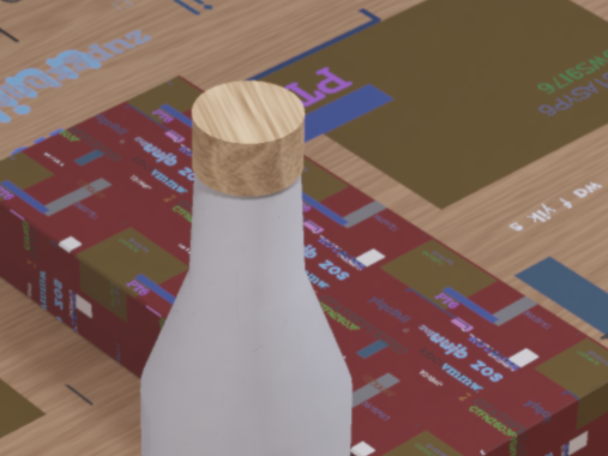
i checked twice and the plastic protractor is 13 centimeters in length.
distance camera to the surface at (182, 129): 125.8 centimeters.
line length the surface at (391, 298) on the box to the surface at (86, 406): 11.1 centimeters.
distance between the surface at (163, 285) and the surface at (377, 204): 8.9 centimeters.
